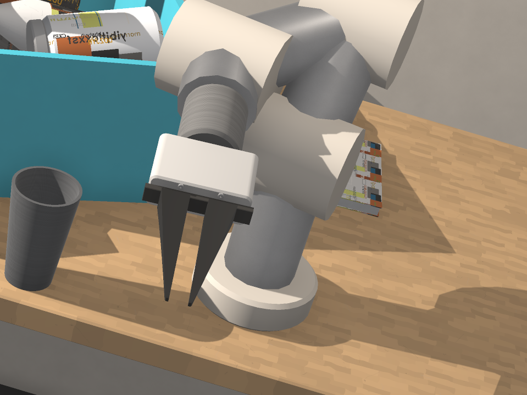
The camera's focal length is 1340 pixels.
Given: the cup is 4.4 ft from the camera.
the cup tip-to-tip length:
0.4 ft
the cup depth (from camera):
4.4 ft
